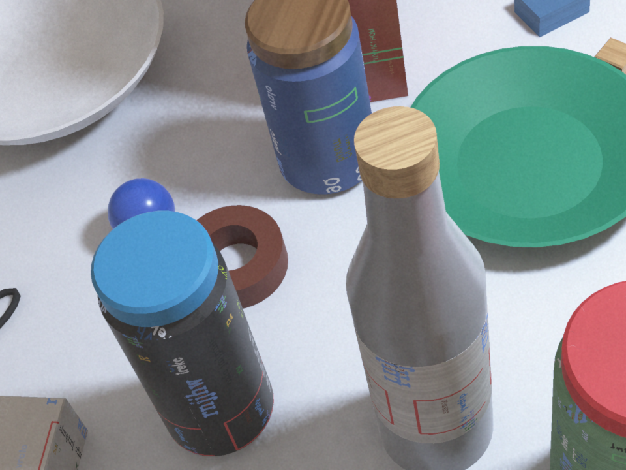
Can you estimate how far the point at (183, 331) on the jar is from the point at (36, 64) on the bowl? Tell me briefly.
Approximately 14.2 inches.
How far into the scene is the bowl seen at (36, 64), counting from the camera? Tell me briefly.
Roughly 31.5 inches from the viewpoint.
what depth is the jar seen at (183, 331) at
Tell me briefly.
About 19.9 inches from the camera.
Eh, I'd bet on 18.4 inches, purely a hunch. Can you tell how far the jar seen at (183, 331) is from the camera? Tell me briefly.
It's 19.9 inches away.
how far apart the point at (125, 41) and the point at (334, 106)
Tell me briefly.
Approximately 8.7 inches.
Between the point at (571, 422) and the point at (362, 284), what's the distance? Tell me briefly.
Approximately 4 inches.
